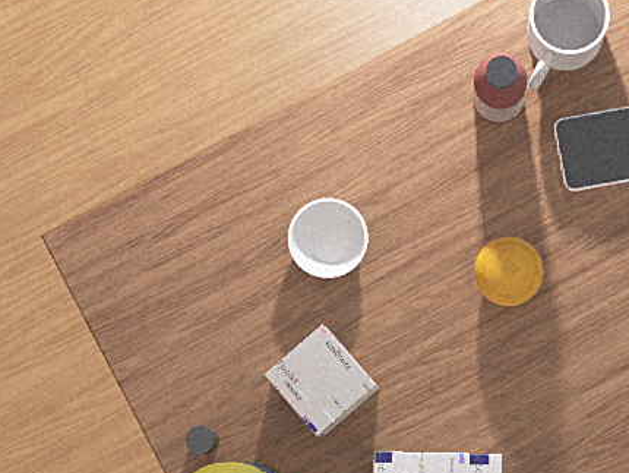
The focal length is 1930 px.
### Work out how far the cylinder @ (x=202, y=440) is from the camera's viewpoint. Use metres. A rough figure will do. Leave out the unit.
1.9

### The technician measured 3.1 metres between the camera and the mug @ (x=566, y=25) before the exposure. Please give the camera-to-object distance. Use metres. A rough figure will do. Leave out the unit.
3.1

